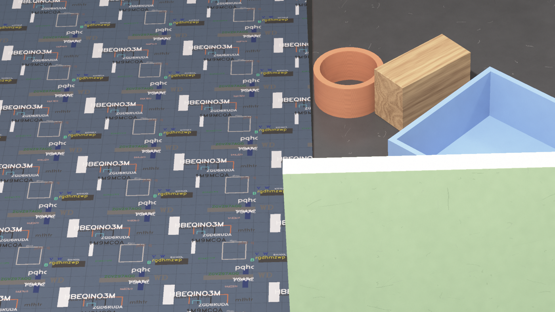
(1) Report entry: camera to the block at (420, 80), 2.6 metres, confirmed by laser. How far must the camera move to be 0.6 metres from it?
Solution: Going by the figure you gave, it's 2 metres.
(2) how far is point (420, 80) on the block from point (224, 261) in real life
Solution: I get 0.86 metres.
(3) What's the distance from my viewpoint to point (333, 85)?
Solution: Depth: 2.64 metres.
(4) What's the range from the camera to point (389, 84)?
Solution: Depth: 2.61 metres.
